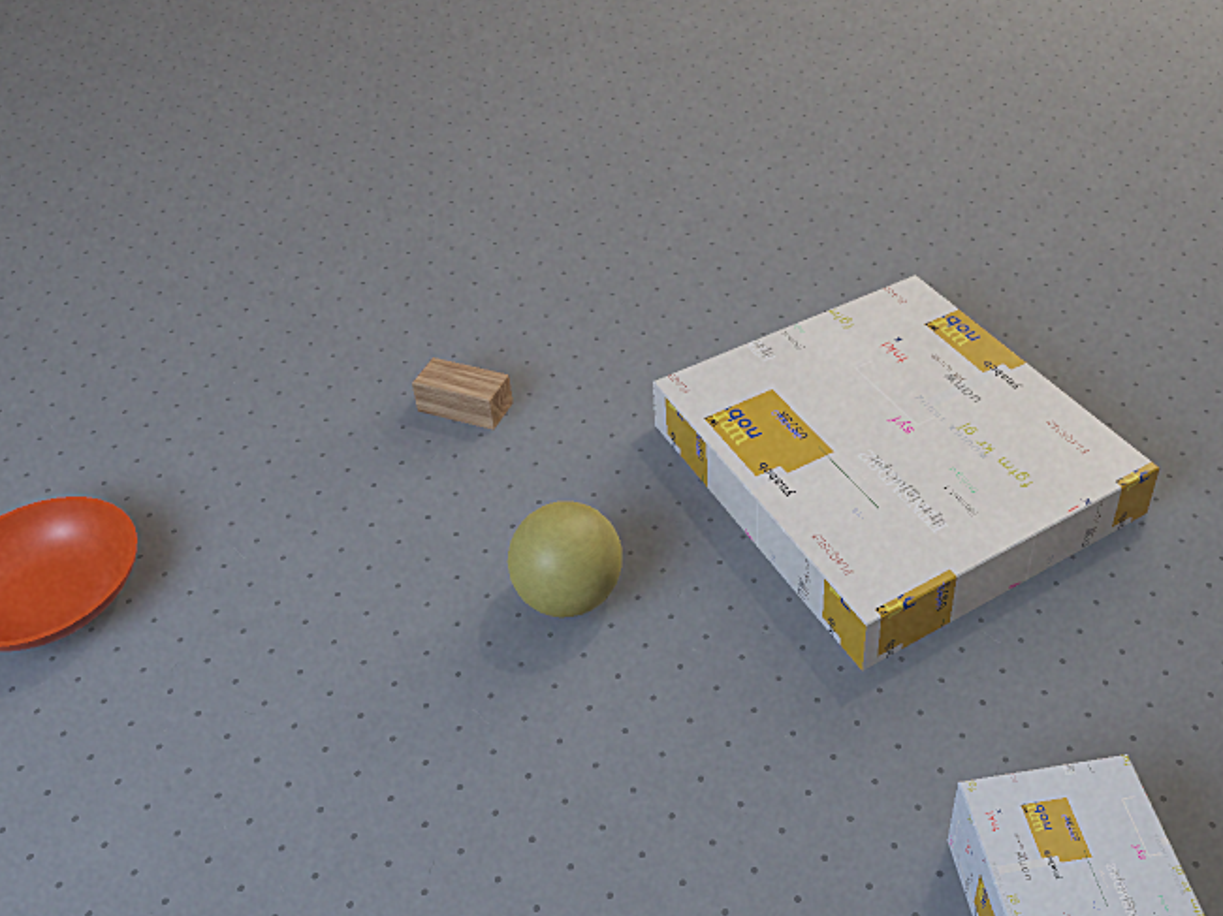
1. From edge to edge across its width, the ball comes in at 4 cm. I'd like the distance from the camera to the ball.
Roughly 44.2 cm
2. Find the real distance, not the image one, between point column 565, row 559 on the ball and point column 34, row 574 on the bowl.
Roughly 21.4 cm
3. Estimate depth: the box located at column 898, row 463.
Roughly 49 cm
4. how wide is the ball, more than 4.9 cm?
Nope
